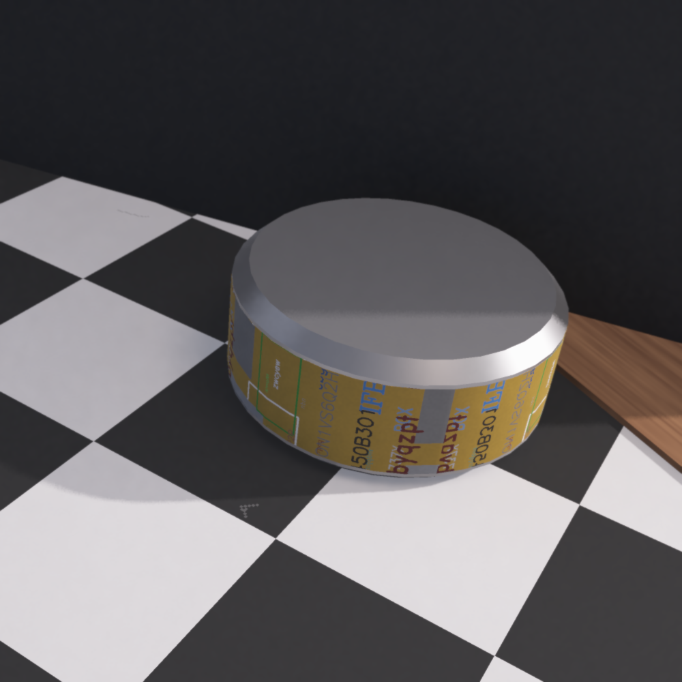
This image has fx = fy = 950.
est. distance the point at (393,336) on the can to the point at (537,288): 5 cm
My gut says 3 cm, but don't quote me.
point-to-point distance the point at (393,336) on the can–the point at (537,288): 5 cm
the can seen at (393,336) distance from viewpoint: 21 cm
